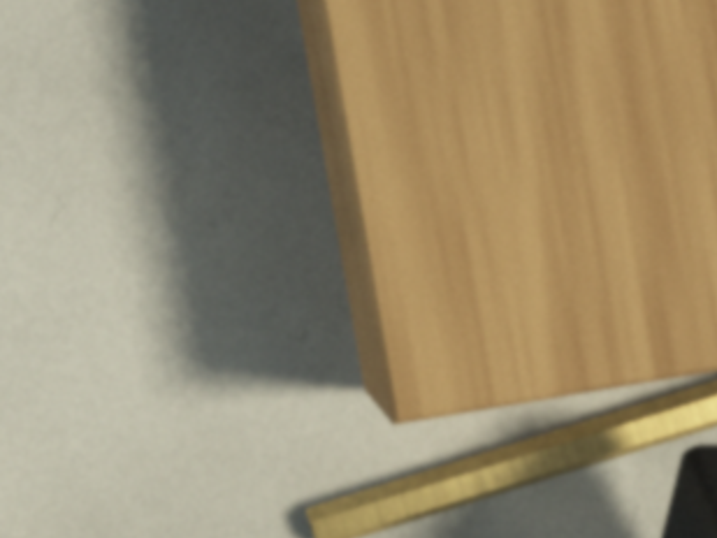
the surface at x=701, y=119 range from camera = 0.111m
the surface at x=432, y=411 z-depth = 0.11m
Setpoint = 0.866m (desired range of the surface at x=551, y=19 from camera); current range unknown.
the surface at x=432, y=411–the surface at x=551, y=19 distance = 0.034m
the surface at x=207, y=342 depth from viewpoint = 0.138m
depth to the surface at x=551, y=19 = 0.11m
